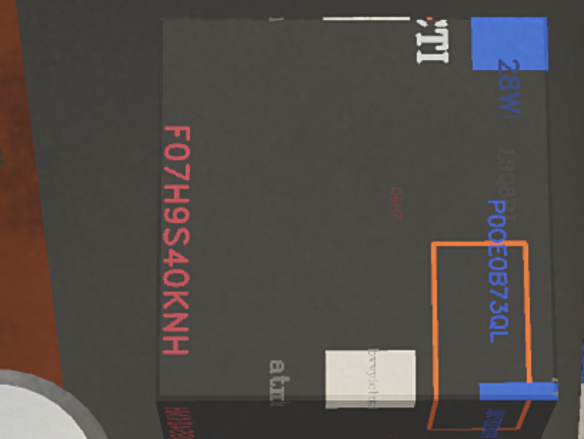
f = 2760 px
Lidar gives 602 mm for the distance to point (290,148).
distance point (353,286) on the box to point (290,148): 34 mm
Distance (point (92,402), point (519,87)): 273 mm
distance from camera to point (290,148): 602 mm
